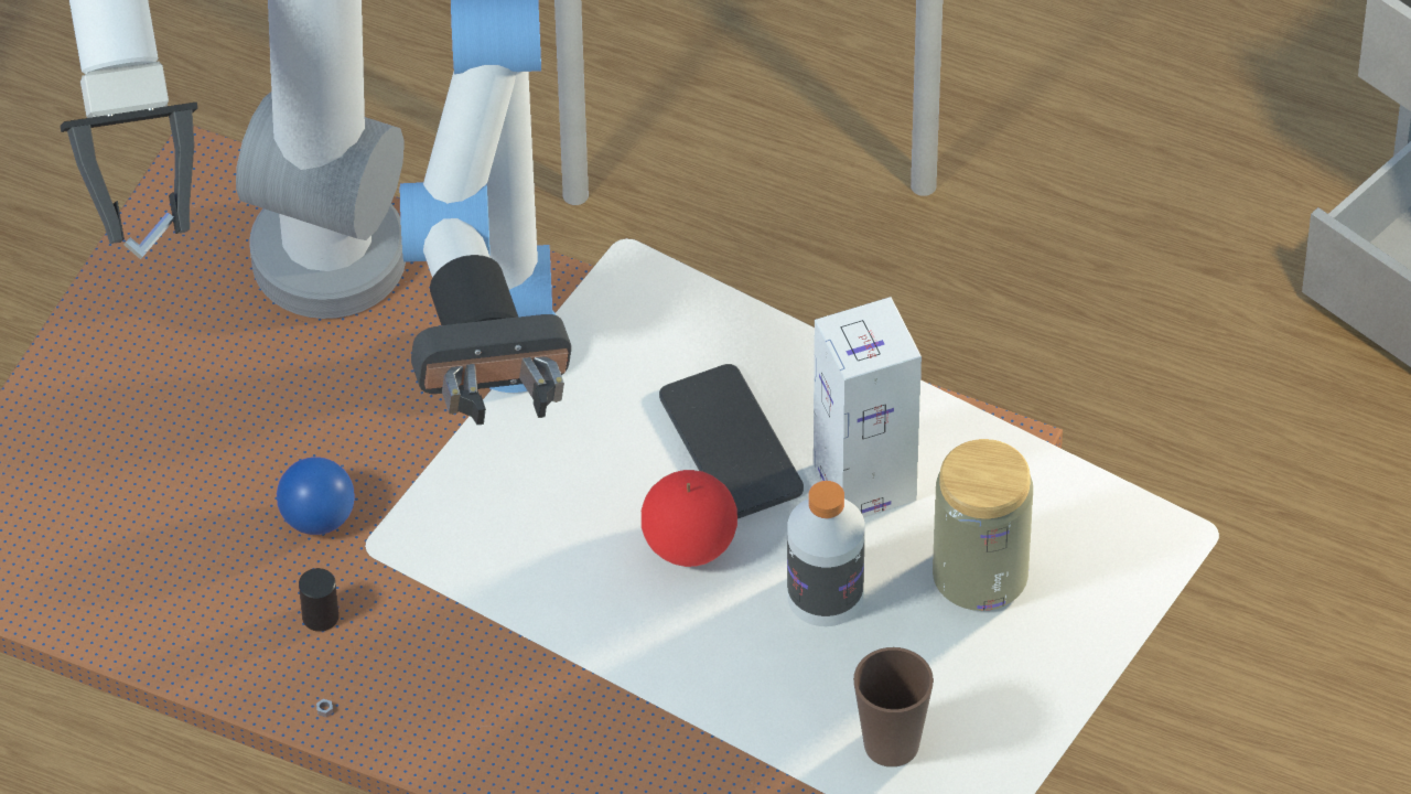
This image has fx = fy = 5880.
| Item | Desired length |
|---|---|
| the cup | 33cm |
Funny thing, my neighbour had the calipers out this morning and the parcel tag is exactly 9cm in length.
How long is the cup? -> 10cm
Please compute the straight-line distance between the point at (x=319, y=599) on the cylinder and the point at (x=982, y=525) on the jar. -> 56cm
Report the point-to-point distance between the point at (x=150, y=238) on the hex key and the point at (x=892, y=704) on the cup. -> 73cm
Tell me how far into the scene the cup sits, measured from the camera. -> 490cm
